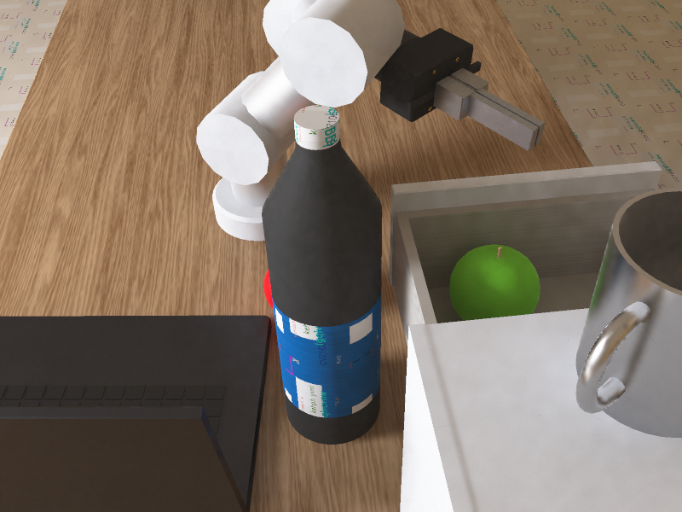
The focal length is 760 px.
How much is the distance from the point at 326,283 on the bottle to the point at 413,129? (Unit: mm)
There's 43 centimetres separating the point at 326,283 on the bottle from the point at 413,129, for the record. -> 430 millimeters
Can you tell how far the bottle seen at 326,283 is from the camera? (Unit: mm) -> 416 millimeters
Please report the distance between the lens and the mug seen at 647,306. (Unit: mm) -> 269 millimeters
